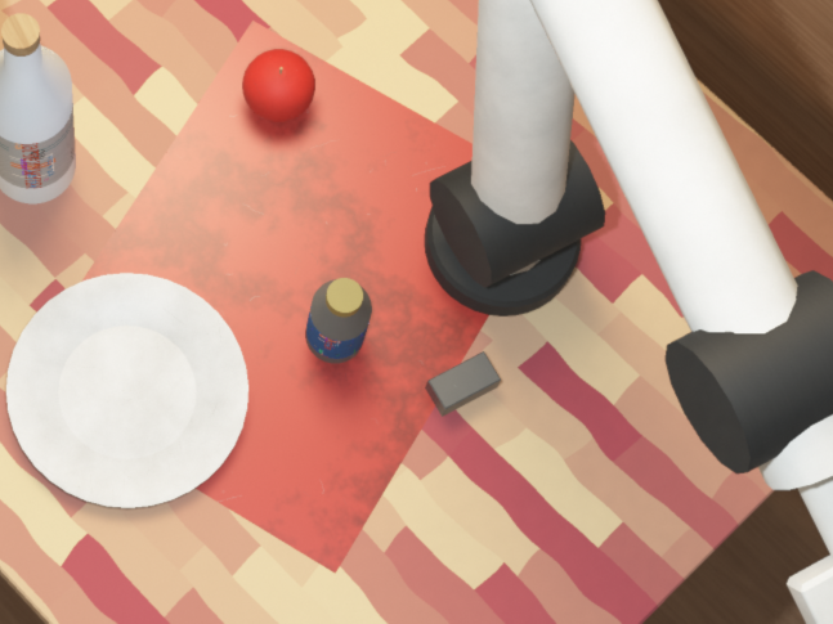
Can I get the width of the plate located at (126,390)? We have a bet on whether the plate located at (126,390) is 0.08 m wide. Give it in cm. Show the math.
Depth ~ 224.8 cm
Edge pixels: (10, 361), (244, 419)
Size in pixels = sqrt((244 - 10)**2 + (419 - 361)**2) = 241 px
Focal length ~ 2630 px
True size = depth * size in pixels / focal length = 224.8 * 241 / 2630 = 20.6 cm
